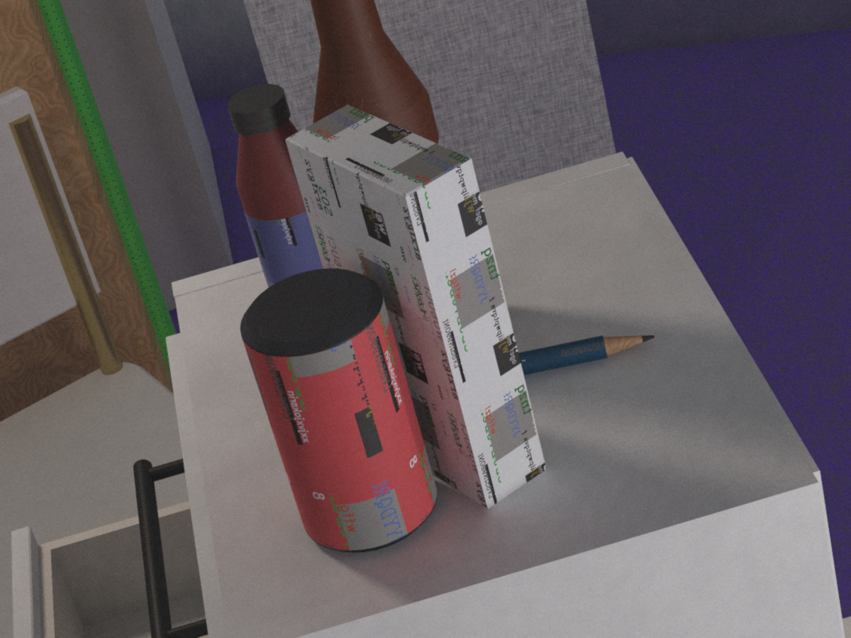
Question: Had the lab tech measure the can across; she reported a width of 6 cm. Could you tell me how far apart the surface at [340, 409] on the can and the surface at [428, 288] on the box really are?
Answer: Straight line: 6.3 cm.

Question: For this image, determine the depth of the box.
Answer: It's 84.5 cm away.

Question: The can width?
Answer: 6 cm

